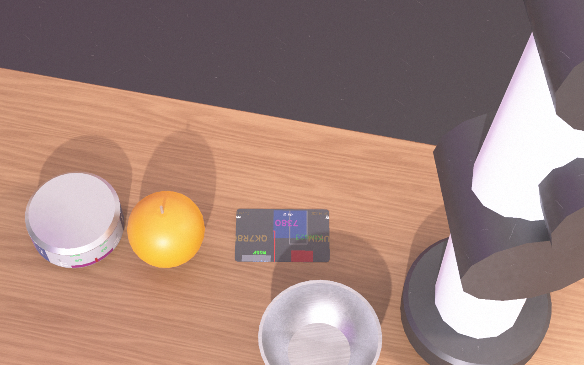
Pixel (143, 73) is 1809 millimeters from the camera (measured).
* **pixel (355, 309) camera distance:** 877 millimeters
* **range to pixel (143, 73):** 1809 millimeters
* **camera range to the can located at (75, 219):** 907 millimeters
